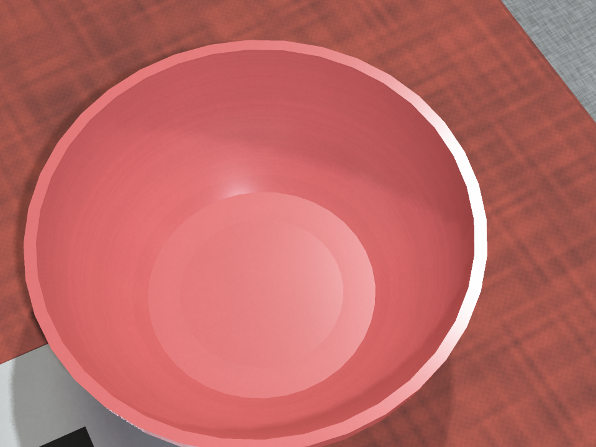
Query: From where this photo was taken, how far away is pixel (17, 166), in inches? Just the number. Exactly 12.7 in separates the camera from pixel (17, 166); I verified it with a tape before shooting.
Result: 12.7
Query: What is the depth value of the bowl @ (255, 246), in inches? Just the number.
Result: 12.1
